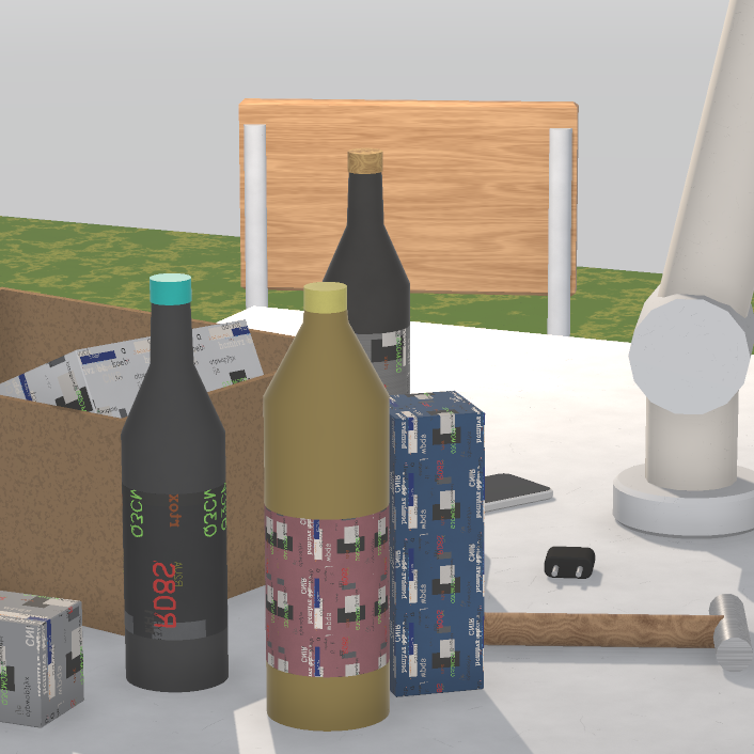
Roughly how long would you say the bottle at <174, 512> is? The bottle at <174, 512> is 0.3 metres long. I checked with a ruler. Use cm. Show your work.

True size = 30.0 cm (as stated)
Answer: 30.0 cm
